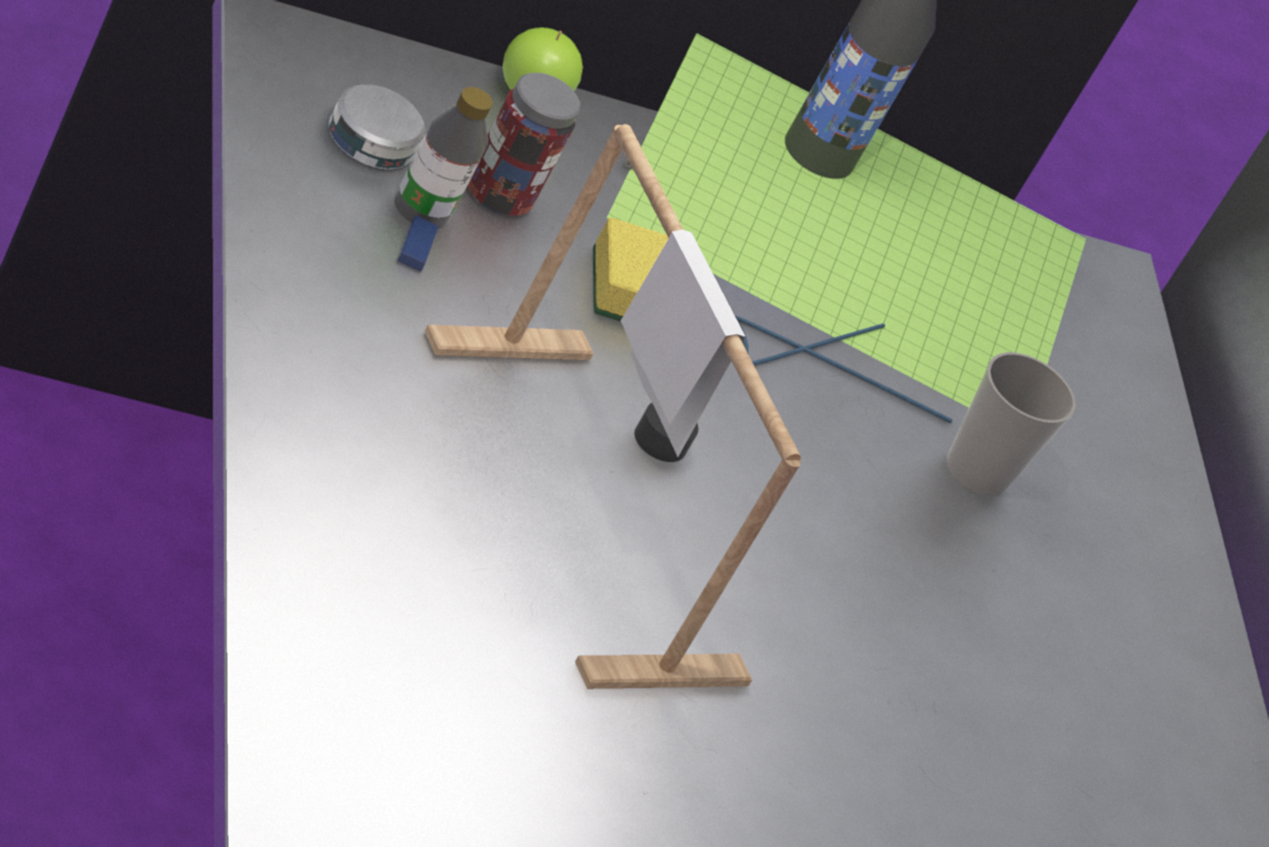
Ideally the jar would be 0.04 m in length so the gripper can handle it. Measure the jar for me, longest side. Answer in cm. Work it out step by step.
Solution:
Distance ≈ 382.7 cm
Opposite edges: (491, 210), (557, 78)
Size in pixels = √((557 − 491)² + (210 − 78)²) = 148 px
Focal length ≈ 4160 px
True size = distance × size in pixels ÷ focal length = 382.7 × 148 ÷ 4160 = 13.6 cm
